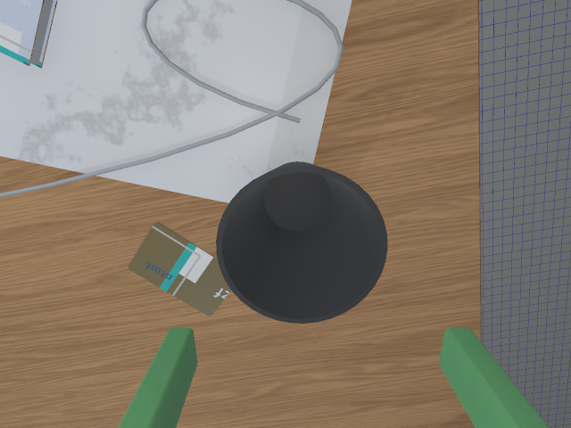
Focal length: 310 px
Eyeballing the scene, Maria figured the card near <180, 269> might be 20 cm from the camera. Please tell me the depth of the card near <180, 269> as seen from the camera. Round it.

27 cm.

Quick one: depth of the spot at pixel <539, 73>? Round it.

97 cm.

